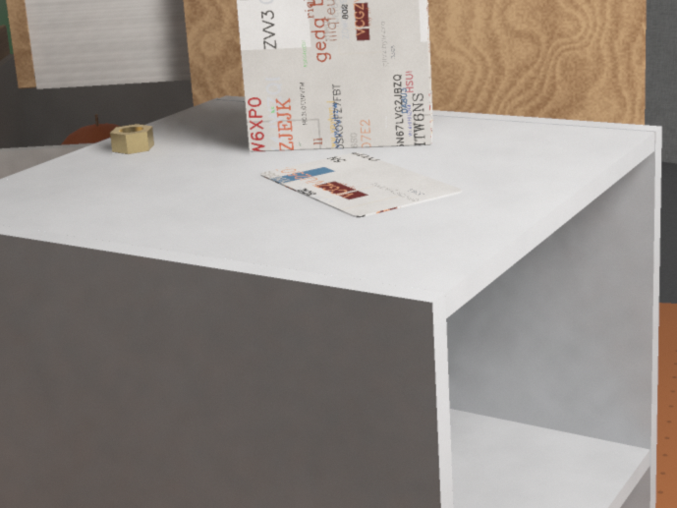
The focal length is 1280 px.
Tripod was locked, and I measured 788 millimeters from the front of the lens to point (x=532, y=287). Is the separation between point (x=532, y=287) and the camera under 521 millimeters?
no
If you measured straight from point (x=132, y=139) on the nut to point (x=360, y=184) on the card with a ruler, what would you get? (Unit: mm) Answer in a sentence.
Taking depth into account, point (x=132, y=139) on the nut and point (x=360, y=184) on the card are 161 millimeters apart.
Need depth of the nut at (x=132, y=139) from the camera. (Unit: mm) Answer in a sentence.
Relative to the camera, the nut at (x=132, y=139) sits at a depth of 740 millimeters.
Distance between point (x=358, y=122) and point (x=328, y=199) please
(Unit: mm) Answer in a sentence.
As the crow flies, point (x=358, y=122) to point (x=328, y=199) is 101 millimeters.
